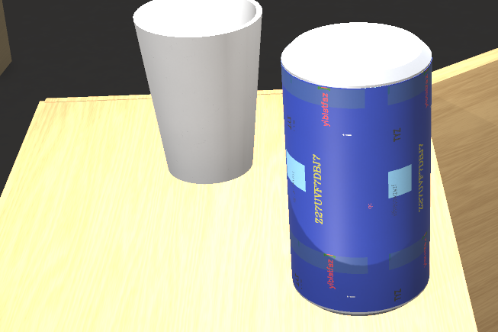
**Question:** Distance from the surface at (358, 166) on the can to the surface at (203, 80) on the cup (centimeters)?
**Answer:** roughly 15.1 centimeters

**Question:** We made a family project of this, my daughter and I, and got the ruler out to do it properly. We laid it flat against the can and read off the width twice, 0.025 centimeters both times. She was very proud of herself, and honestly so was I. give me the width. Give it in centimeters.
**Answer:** I think there's been a mix-up: it looks like 6.4 centimeters, not 0.025 centimeters.

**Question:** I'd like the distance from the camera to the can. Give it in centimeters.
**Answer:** roughly 53.1 centimeters

